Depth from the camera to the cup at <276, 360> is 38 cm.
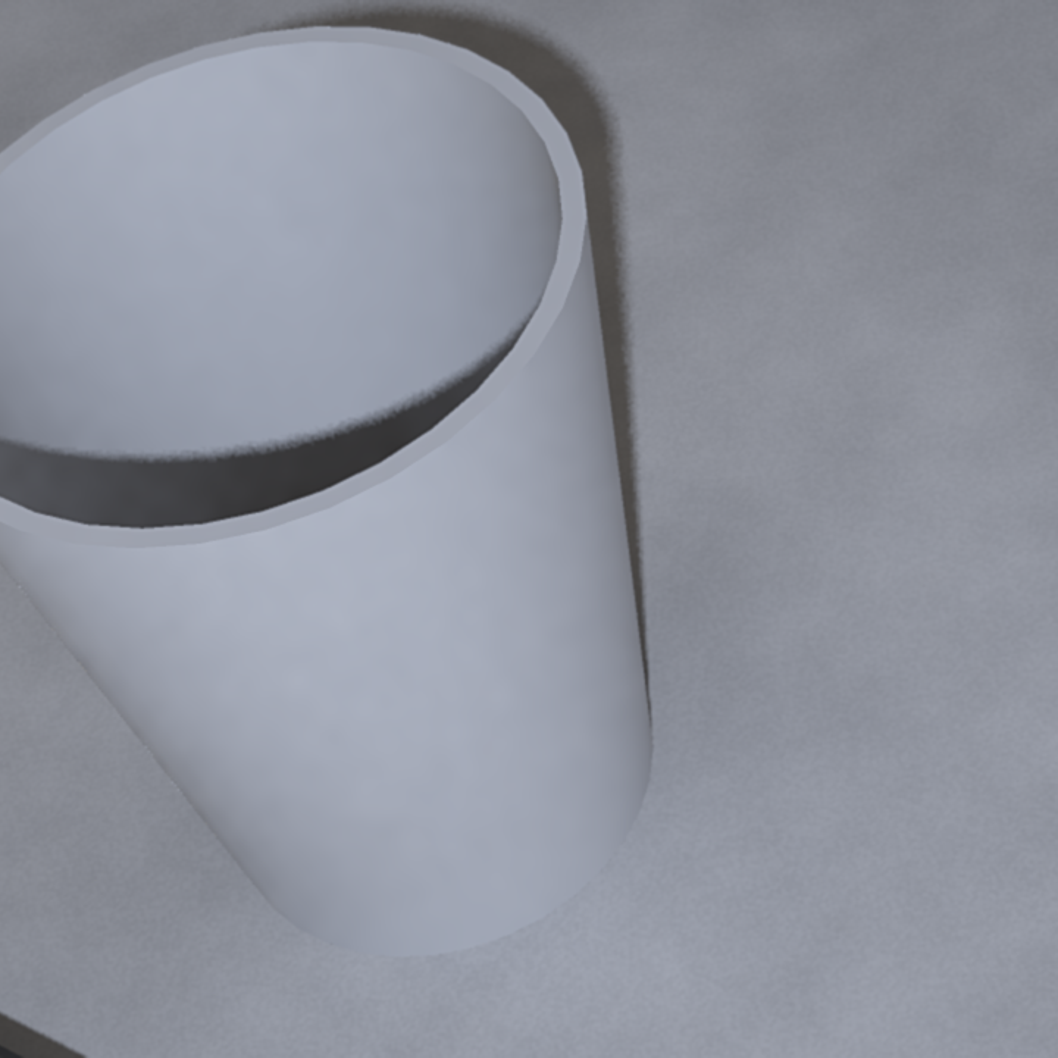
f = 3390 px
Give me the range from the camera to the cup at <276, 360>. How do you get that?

Distance from the camera = 38.0 cm (from the question)
Answer: 38.0 cm
